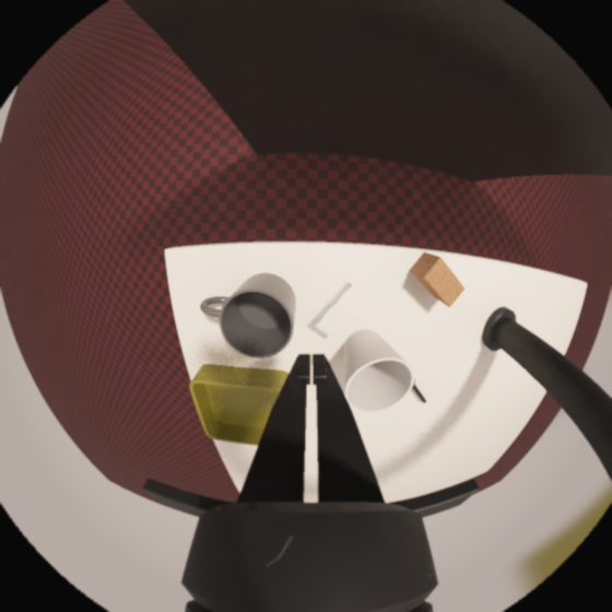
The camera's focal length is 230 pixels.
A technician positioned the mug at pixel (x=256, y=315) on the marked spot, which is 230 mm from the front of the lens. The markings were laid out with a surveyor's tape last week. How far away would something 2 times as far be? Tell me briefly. That comes to 460 mm.
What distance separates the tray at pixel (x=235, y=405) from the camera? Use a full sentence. In camera coordinates, the tray at pixel (x=235, y=405) has a depth of 279 mm.
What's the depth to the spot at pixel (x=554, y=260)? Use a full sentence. The range from the camera to the spot at pixel (x=554, y=260) is 708 mm.
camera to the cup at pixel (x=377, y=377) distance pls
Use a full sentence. The scene depth at the cup at pixel (x=377, y=377) is 226 mm.
